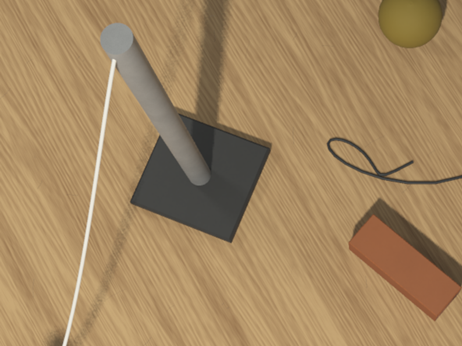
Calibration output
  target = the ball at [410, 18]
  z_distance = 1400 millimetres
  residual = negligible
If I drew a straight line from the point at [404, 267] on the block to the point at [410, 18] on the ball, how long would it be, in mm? About 310 mm
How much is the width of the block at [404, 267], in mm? About 51 mm
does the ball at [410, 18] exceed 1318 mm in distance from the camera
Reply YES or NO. YES
